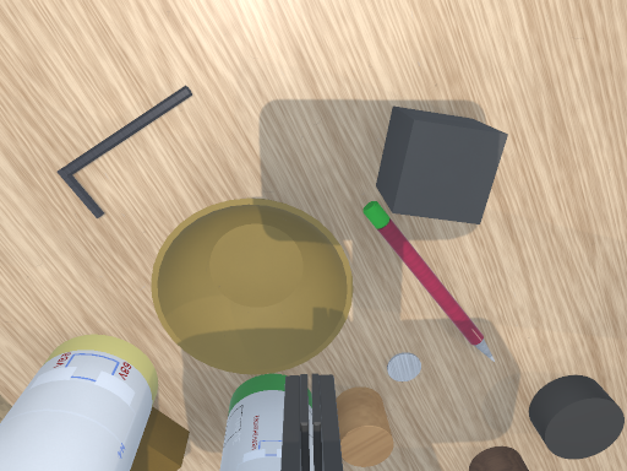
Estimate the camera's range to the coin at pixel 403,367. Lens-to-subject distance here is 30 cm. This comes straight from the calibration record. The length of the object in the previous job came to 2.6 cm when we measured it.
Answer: 30 cm
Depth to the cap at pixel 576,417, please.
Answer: approximately 29.8 cm
